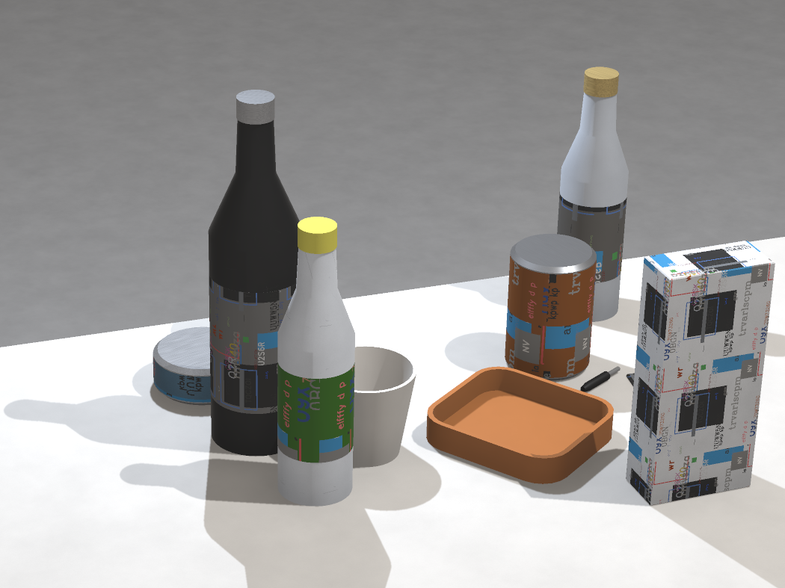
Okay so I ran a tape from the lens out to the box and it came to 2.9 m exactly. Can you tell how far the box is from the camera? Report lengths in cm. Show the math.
Distance from the camera: about 290.0 cm (given)
So the depth is 290.0 cm.
